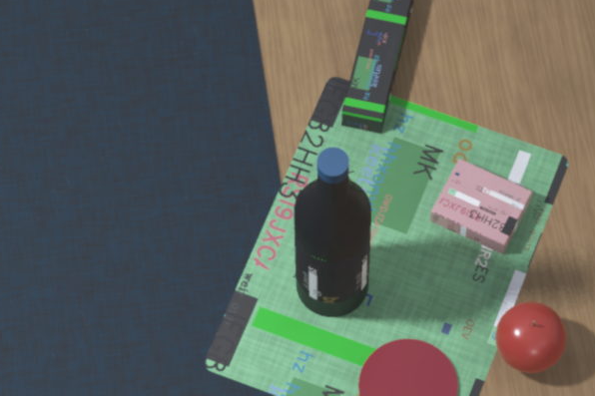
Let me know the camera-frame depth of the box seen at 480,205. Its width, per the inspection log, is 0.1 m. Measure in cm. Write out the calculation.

True size = 10.0 cm (from the question)
Edge pixels: (443, 189), (518, 223)
Size in the image = √((518 − 443)² + (223 − 189)²) = 82 px
Focal length ≈ 2560 px
Distance from the camera = focal length × true size ÷ size in the image = 2560 × 10.0 ÷ 82 = 312.2 cm
